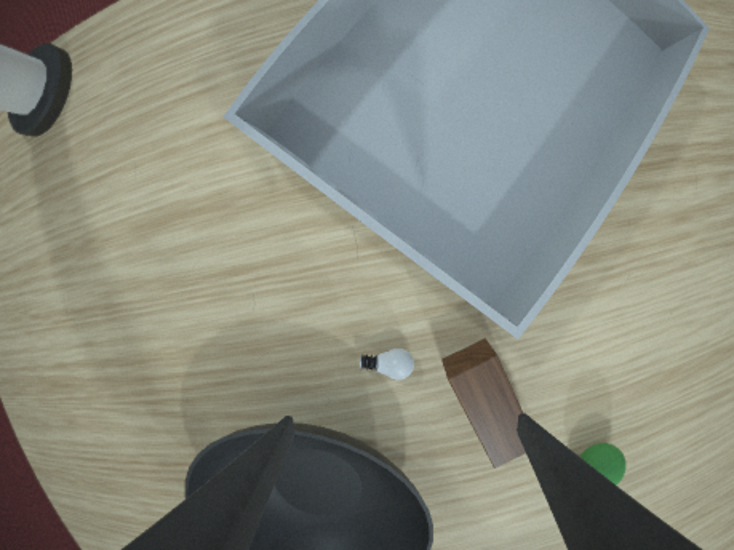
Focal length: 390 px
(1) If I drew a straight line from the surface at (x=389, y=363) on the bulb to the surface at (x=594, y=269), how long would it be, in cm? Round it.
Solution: 16 centimeters
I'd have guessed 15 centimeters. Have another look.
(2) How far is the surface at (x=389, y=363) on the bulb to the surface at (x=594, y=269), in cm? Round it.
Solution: 16 centimeters
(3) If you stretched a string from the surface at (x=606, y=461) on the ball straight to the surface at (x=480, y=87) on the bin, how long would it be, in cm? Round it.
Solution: 29 centimeters
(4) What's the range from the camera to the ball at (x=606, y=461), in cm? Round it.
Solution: 24 centimeters
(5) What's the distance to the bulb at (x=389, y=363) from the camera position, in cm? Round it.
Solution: 25 centimeters
